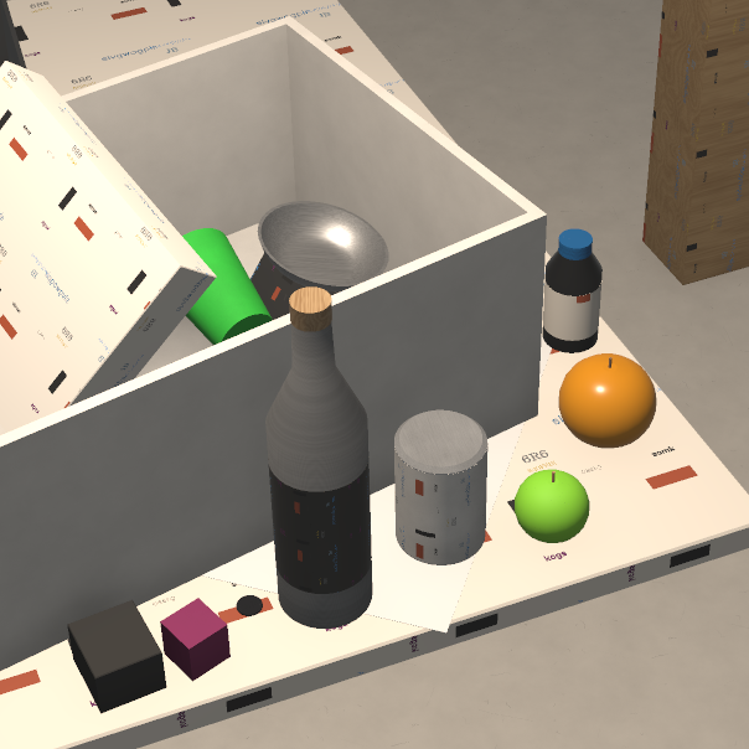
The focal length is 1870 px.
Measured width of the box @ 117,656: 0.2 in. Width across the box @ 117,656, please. About 0.2 feet, going by the photo. Is 0.2 in a typo?
